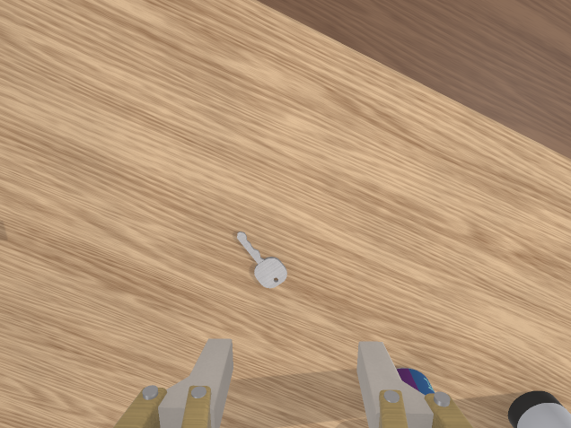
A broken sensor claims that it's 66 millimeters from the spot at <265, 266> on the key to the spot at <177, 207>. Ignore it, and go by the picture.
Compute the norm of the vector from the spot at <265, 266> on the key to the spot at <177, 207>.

84 millimeters

